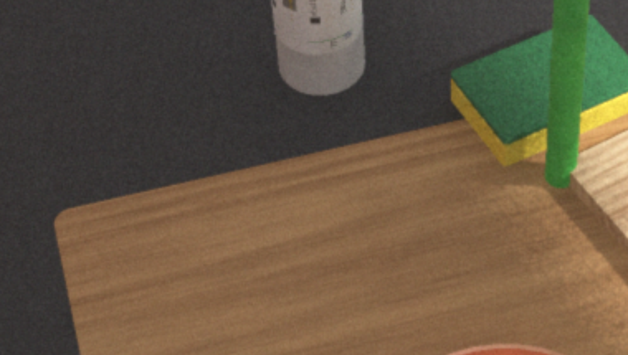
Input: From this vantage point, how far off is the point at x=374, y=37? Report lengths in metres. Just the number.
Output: 1.273
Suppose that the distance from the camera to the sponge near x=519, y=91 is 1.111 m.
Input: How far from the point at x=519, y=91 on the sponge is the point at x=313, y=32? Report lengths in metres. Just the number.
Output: 0.133
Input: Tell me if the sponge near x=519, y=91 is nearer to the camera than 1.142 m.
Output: yes
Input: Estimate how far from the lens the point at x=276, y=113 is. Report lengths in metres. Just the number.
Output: 1.148
